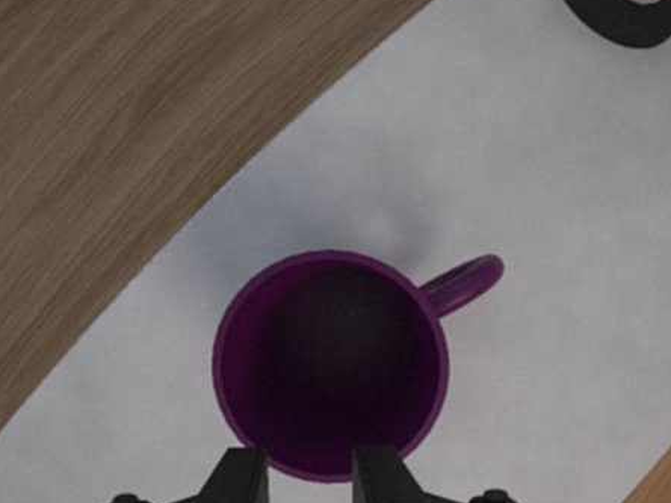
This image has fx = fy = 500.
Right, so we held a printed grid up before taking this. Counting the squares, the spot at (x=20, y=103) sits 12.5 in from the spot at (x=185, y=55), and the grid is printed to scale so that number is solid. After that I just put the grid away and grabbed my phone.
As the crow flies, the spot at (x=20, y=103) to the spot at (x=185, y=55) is 12.5 in.
